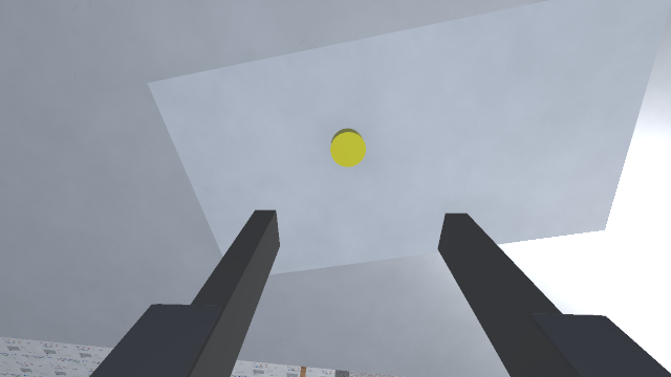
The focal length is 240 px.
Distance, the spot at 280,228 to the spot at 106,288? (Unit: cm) 25.4 cm
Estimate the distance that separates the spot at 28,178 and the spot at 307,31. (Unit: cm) 33.1 cm
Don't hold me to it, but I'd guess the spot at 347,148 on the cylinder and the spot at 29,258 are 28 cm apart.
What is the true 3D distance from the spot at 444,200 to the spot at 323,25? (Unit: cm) 20.4 cm
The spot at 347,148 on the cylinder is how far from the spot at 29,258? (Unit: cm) 41.4 cm
